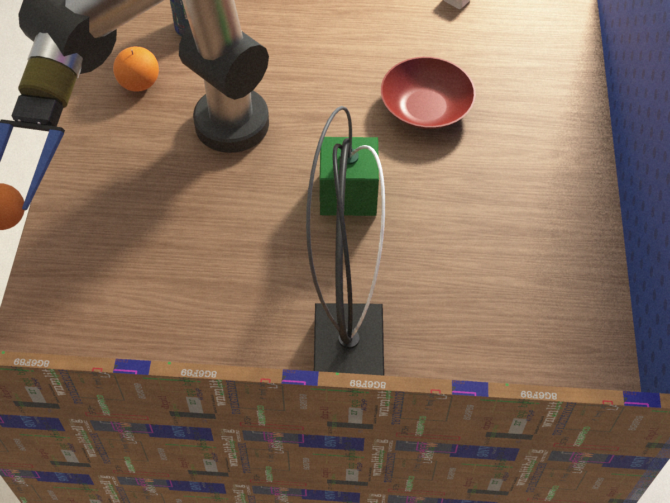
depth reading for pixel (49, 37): 1.4 metres
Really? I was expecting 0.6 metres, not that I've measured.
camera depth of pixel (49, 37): 1.4 metres
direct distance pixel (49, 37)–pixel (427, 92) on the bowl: 0.7 metres
